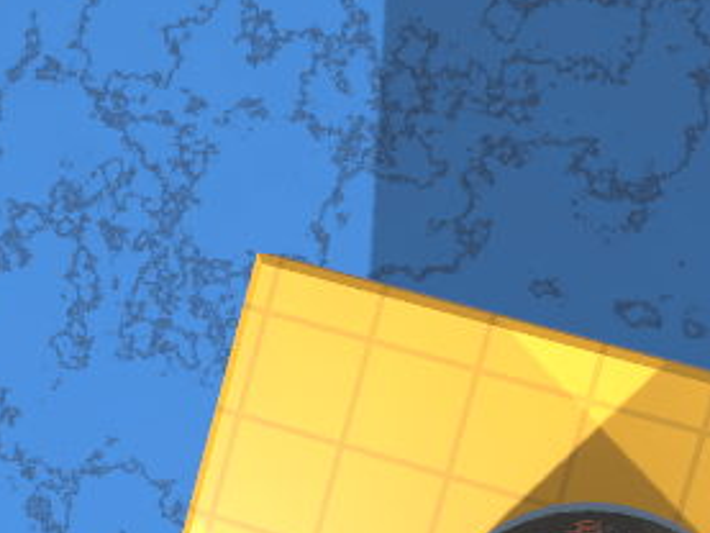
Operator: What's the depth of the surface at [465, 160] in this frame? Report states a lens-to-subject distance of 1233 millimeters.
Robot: The scene depth at the surface at [465, 160] is 1233 millimeters.
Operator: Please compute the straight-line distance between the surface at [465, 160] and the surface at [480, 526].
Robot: The straight-line distance between the surface at [465, 160] and the surface at [480, 526] is 896 millimeters.
